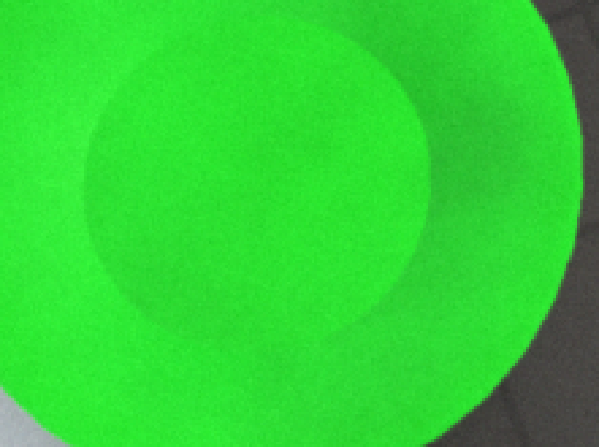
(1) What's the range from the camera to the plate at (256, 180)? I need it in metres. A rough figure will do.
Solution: 0.25 m
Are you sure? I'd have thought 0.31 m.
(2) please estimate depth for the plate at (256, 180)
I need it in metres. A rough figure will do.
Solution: 0.25 m
